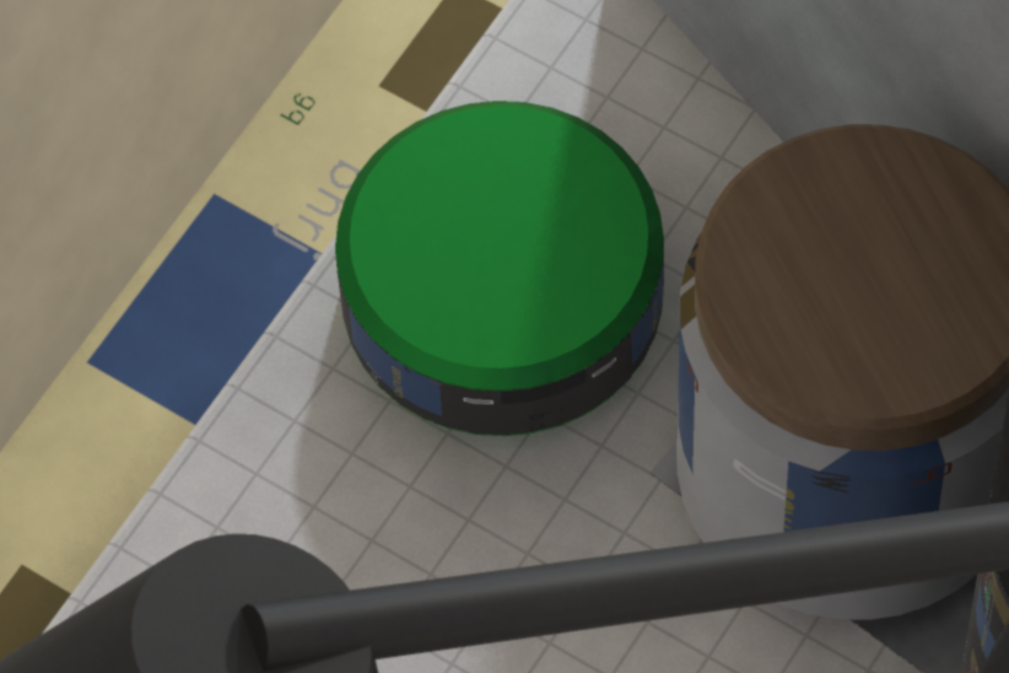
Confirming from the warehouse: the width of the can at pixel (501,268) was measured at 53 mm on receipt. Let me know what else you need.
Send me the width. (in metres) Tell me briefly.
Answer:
0.053 m wide.
